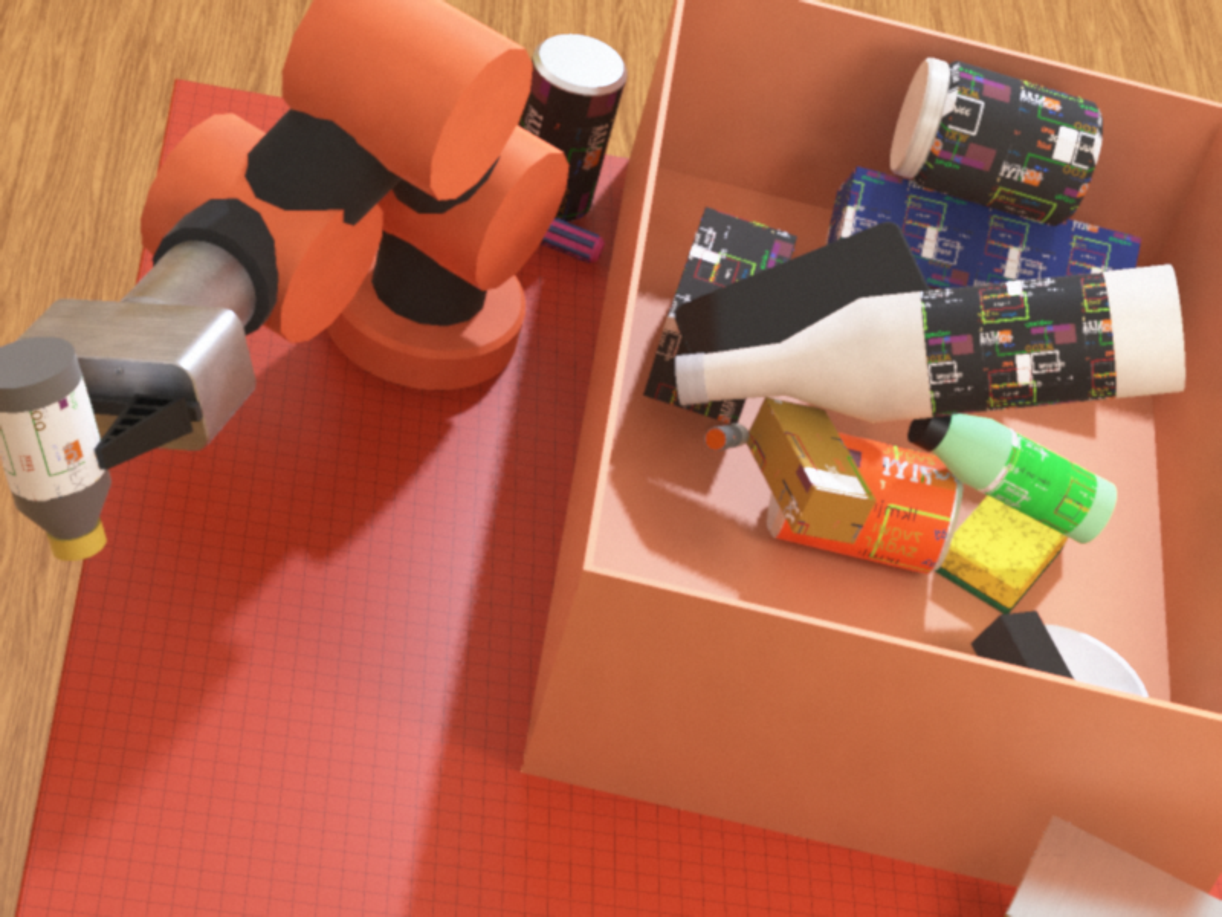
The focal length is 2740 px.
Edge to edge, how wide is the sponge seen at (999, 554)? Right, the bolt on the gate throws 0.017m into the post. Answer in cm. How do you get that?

Depth ~ 174.6 cm
Opposite edges: (958, 528), (1037, 577)
Apparent size = sqrt((1037 - 958)**2 + (577 - 528)**2) = 93 px
Physical size = depth * apparent size / focal length = 174.6 * 93 / 2740 = 5.9 cm
